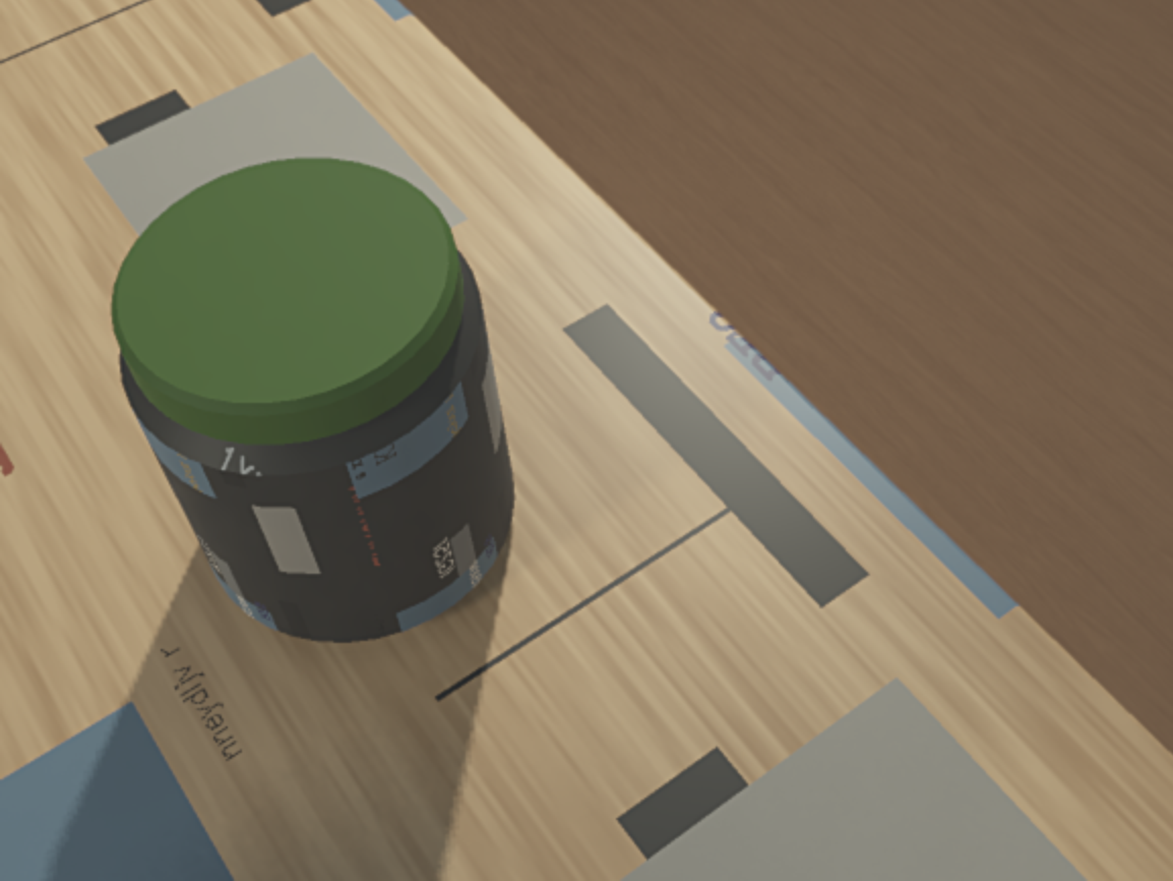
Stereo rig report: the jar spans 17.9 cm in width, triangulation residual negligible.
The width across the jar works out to 17.9 cm.
